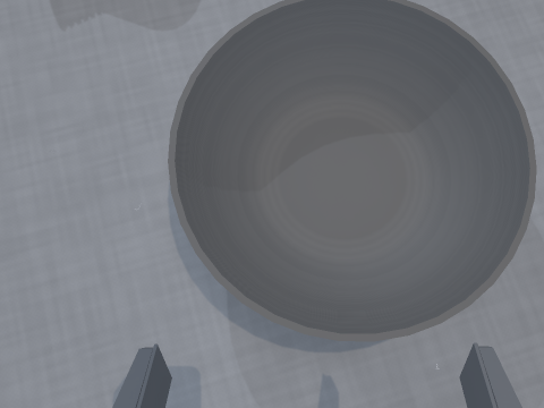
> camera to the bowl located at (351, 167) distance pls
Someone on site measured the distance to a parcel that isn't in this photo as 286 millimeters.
244 millimeters
